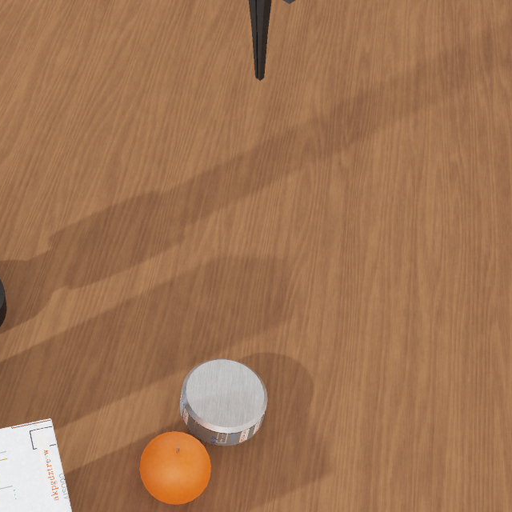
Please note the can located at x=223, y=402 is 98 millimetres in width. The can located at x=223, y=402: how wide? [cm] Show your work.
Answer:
Real size ≈ 9.8 cm (given)
Answer: 9.8 cm
